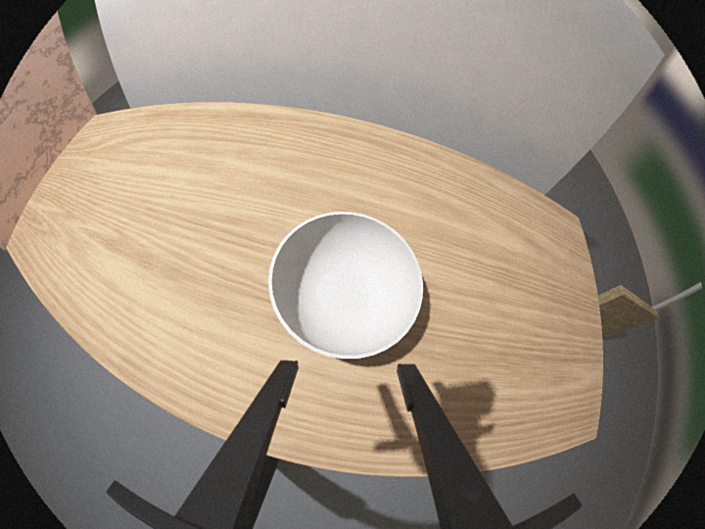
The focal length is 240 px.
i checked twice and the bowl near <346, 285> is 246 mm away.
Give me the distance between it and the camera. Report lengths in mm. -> 246
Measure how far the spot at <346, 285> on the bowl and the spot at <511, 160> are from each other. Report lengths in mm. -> 576
